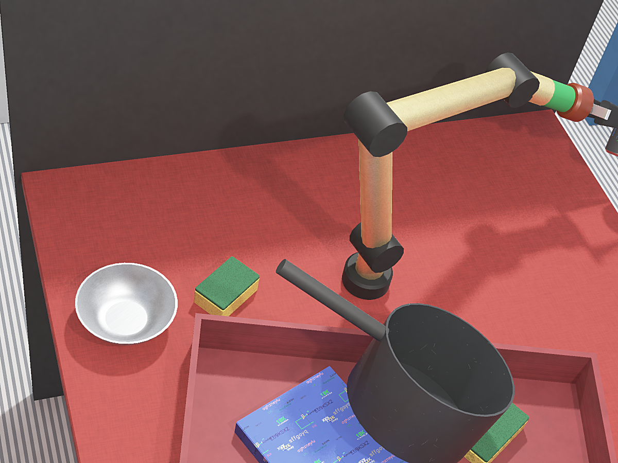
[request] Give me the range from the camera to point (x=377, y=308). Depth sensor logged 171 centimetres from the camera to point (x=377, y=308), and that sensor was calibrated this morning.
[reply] 171 centimetres.
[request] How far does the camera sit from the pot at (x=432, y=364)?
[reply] 158 centimetres.
